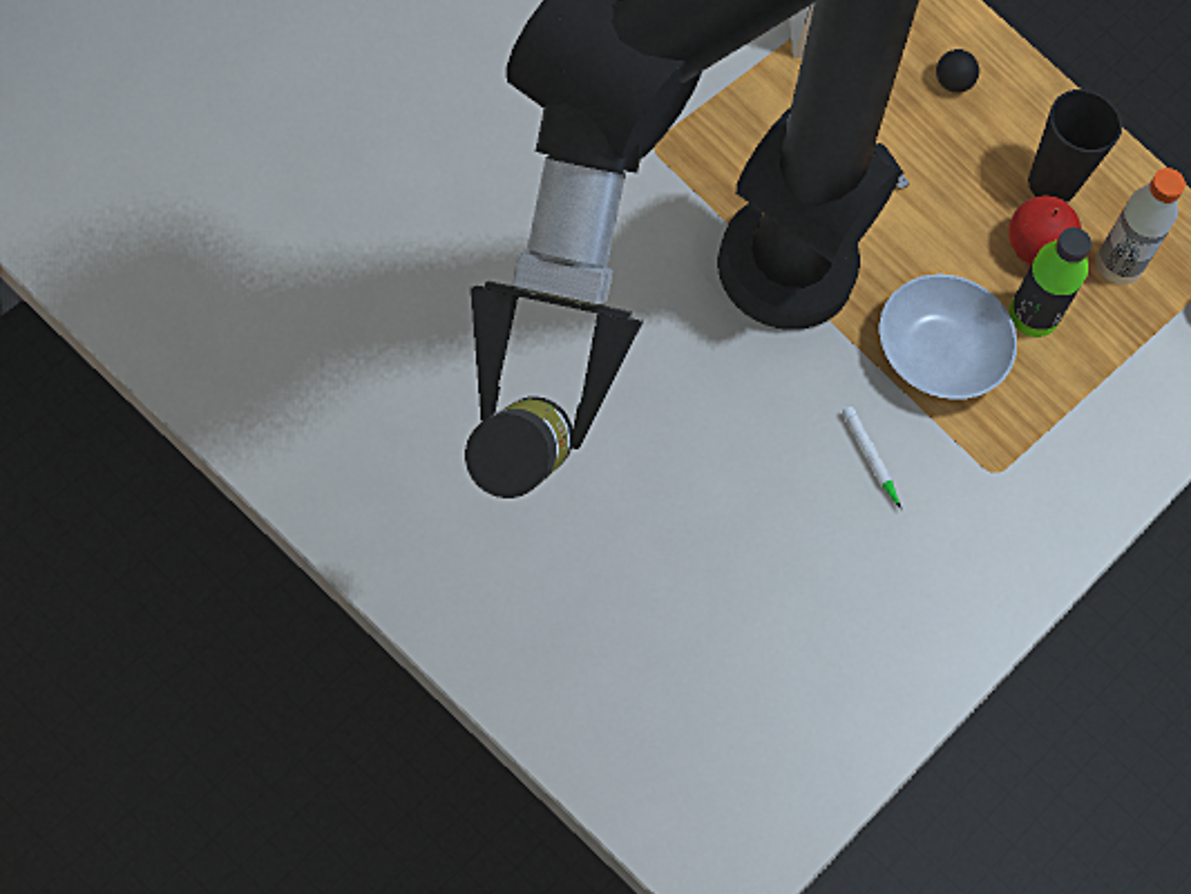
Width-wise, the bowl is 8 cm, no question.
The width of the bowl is 8 cm.
